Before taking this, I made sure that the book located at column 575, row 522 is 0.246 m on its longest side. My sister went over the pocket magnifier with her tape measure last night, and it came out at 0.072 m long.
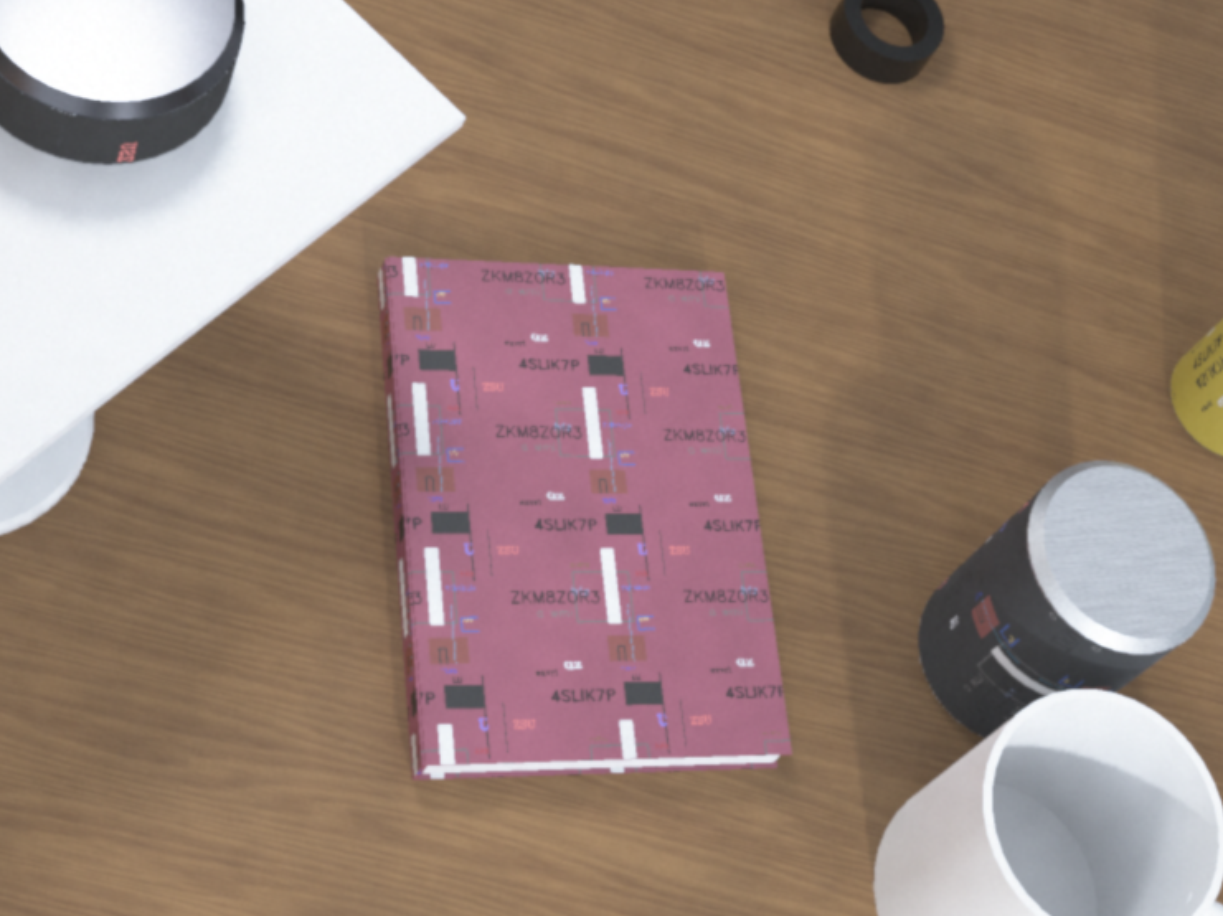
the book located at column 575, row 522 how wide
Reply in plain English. 0.171 m wide.
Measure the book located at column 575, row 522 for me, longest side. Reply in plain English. No need to estimate: it's 0.246 m.
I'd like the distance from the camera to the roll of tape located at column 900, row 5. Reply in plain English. The depth is 1.362 m.
